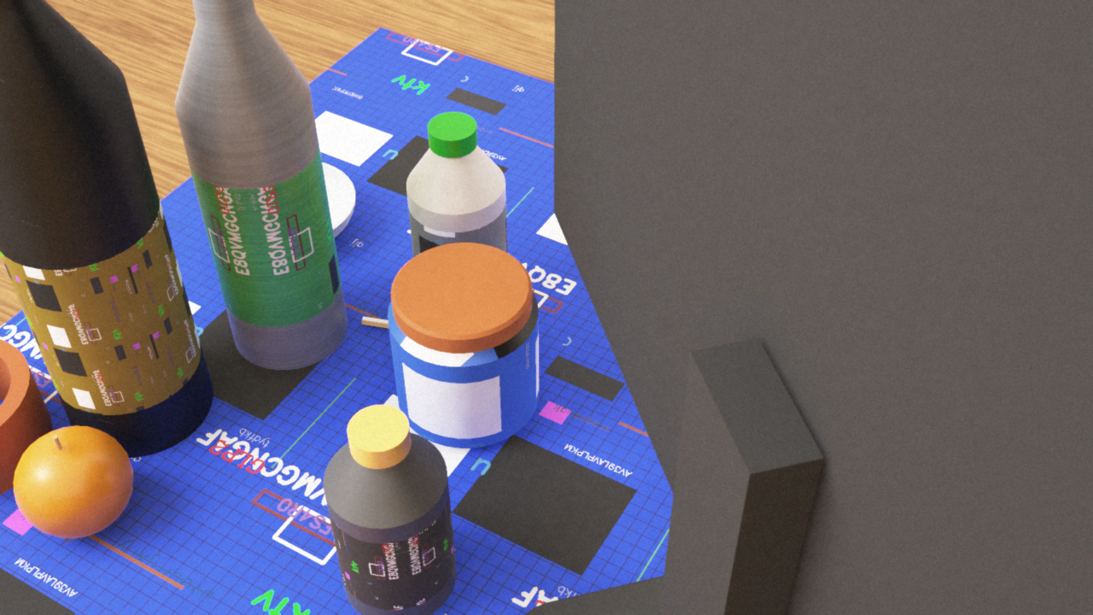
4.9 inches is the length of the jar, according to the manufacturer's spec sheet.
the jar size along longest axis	4.9 inches
